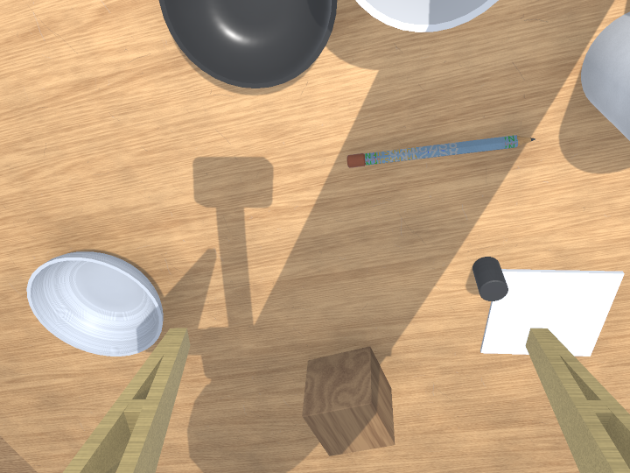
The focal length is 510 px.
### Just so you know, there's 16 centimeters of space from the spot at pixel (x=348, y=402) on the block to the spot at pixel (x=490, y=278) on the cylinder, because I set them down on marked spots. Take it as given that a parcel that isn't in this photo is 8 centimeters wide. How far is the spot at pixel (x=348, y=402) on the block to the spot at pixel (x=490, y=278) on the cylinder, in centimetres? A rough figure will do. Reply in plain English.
It's 16 centimeters.

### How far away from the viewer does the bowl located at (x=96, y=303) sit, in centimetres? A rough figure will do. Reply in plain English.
The depth is 46 centimeters.

